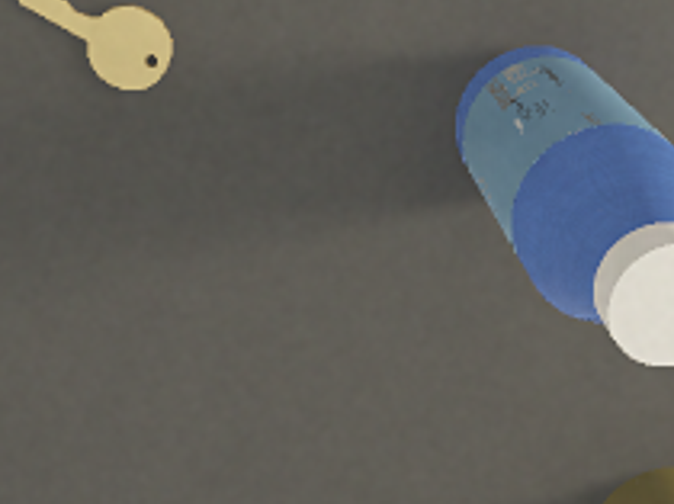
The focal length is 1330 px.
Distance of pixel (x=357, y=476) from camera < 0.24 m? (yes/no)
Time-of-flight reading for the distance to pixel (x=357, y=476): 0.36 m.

no

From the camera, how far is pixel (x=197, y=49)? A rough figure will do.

approx. 0.31 m

